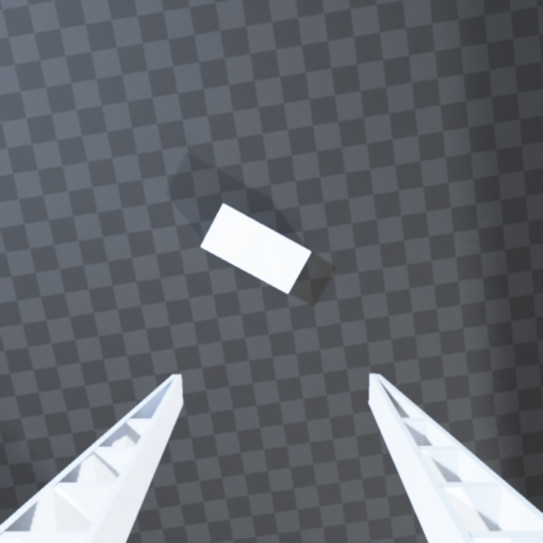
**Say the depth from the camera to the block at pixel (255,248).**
25 cm

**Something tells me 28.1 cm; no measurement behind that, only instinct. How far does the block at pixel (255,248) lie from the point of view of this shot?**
25 cm

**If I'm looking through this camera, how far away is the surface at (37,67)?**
25.6 cm

